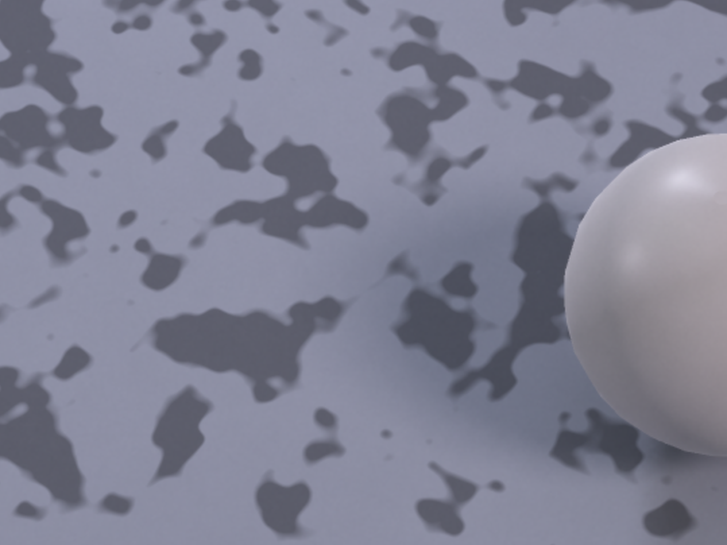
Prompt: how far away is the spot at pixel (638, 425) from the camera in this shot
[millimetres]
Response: 354 millimetres.

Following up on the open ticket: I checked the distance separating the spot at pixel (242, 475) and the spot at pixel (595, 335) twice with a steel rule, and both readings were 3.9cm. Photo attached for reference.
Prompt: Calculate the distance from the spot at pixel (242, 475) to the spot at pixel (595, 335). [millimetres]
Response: 39 millimetres.

